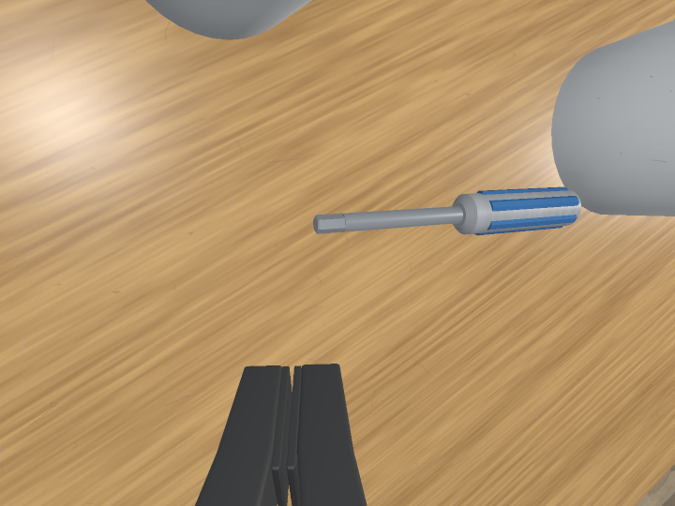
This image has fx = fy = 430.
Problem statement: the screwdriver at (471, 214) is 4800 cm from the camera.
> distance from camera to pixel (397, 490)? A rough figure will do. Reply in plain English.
Approximately 18 cm.
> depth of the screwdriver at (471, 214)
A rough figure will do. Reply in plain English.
4800 cm can't be right. It looks like about 16 cm.
